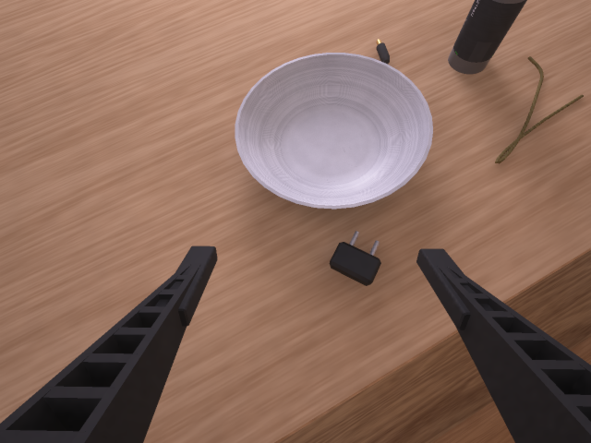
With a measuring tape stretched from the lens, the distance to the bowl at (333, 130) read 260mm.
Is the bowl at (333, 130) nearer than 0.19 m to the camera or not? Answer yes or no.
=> No
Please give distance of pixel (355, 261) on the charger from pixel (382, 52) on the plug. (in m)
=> Measured in 3D, the distance from pixel (355, 261) on the charger to pixel (382, 52) on the plug is 0.224 m.
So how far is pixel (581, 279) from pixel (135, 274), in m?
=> The vector from pixel (581, 279) to pixel (135, 274) has a length of 1.009 m.
